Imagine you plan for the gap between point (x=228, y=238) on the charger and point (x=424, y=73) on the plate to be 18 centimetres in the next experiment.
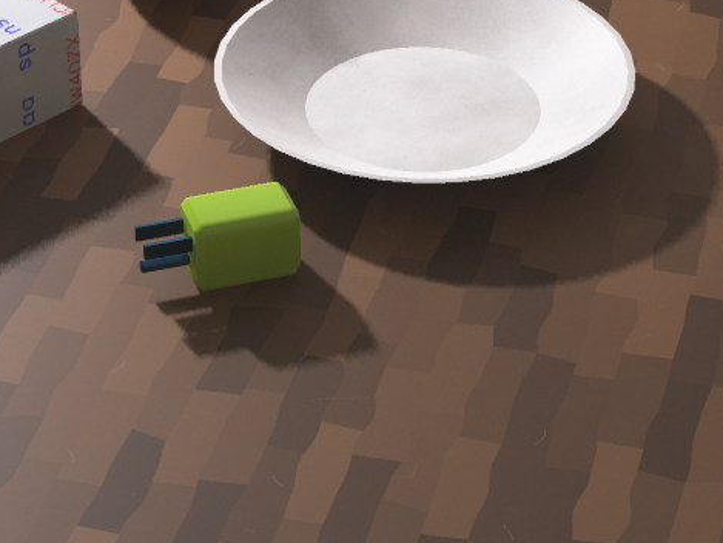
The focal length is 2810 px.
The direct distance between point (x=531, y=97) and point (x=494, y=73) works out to 2.4 centimetres.
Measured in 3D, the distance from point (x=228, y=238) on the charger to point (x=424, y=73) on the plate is 17.1 centimetres.
